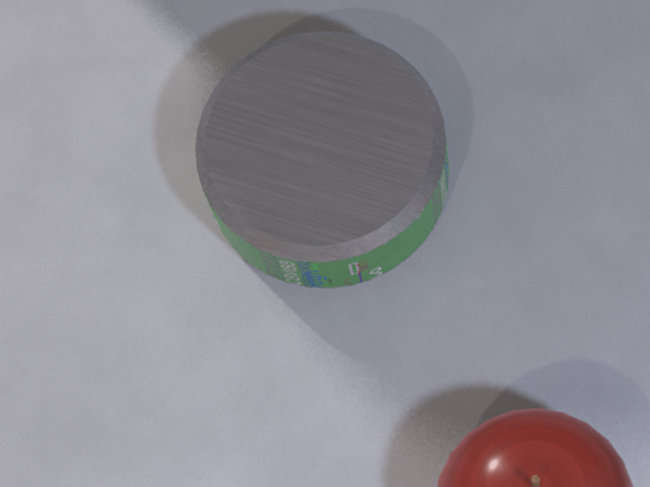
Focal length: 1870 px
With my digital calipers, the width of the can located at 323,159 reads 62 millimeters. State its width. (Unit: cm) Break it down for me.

True size = 6.2 cm, as given
Answer: 6.2 cm
